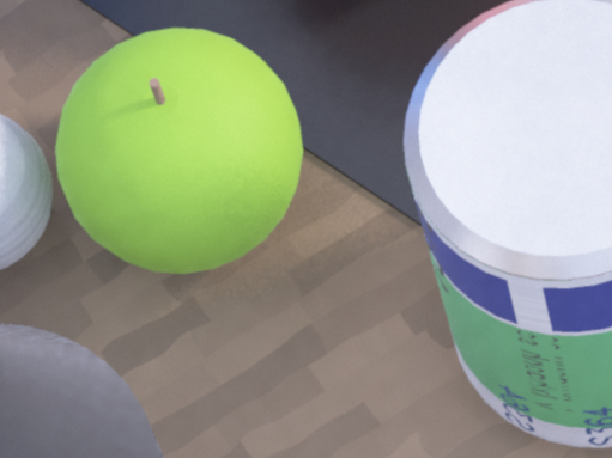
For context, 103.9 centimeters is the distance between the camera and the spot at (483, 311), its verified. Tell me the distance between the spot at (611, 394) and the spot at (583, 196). 6.7 centimeters
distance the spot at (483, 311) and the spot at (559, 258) 3.7 centimeters
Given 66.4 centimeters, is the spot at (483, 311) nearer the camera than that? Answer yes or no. no
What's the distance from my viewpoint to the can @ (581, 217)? 100.9 centimeters
